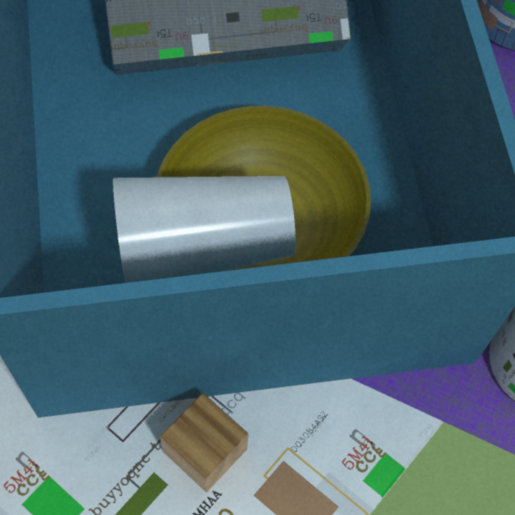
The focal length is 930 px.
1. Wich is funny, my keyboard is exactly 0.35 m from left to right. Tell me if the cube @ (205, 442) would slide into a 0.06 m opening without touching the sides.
Yes
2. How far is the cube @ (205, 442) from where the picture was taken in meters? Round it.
0.58
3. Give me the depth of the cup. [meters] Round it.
0.56
